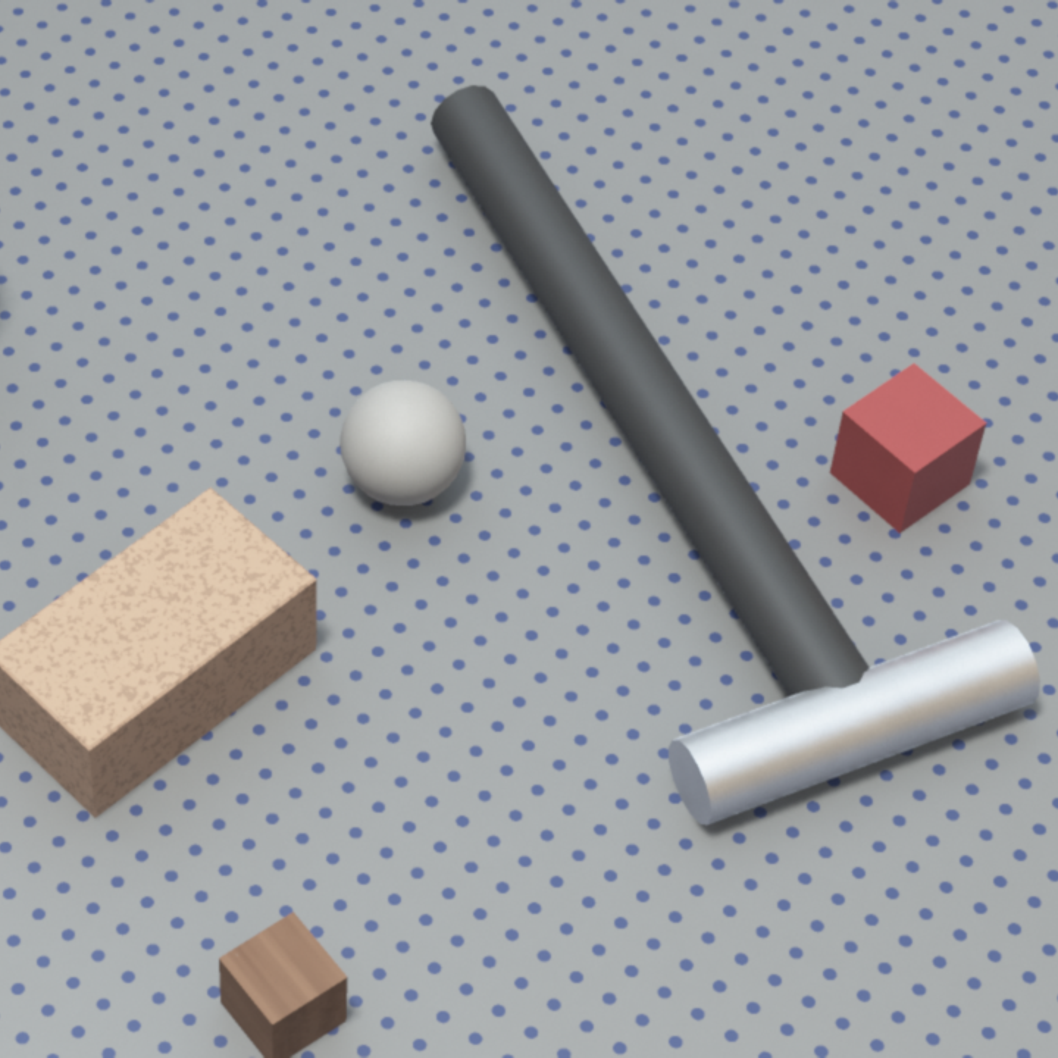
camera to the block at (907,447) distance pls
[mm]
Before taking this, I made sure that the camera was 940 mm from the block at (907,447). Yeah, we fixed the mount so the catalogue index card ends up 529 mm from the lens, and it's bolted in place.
940 mm from the camera.
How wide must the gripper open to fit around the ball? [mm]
36 mm
